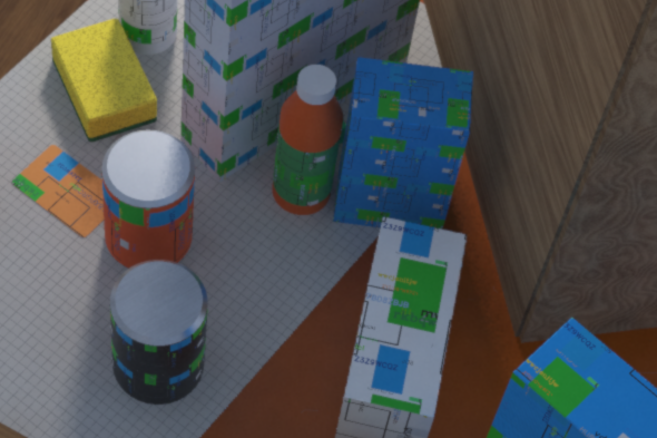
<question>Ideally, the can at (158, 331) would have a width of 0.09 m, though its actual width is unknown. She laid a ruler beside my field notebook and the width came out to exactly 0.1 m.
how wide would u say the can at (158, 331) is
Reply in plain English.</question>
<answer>0.07 m</answer>
